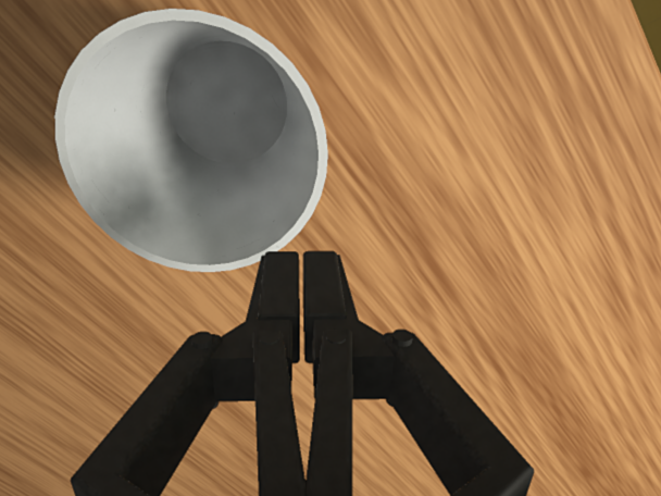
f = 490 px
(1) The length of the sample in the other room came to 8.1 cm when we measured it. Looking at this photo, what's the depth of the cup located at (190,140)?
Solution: The distance between the lens and the cup located at (190,140) is 23 cm.
